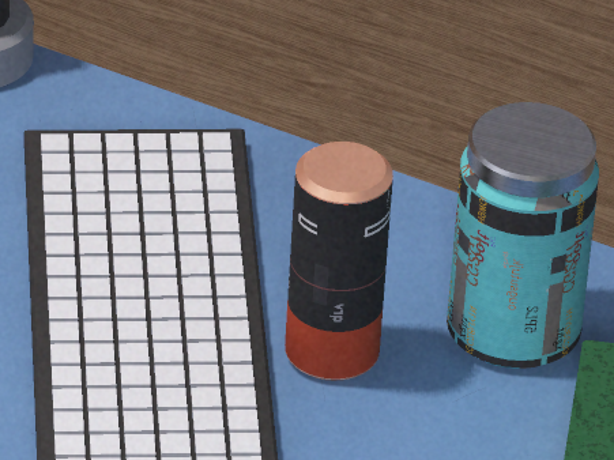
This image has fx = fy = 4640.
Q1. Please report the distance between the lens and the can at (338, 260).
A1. 8.3 feet

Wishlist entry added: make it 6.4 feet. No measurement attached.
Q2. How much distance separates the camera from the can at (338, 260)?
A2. 8.3 feet

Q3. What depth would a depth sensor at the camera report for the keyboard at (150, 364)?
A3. 8.4 feet

